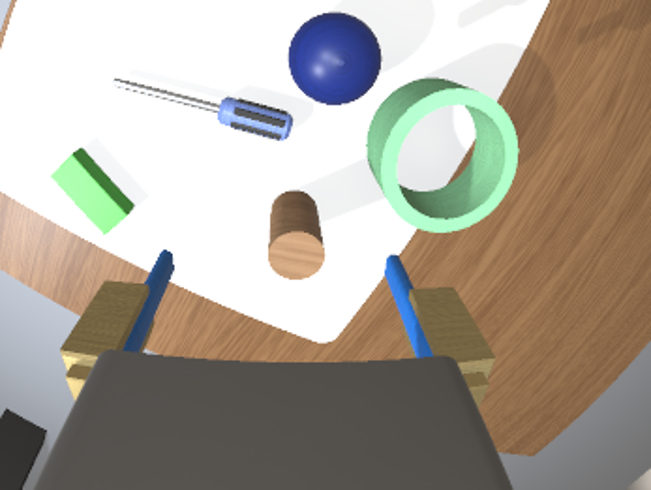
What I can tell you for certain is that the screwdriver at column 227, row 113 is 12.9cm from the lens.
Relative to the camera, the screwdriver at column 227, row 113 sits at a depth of 12.9cm.
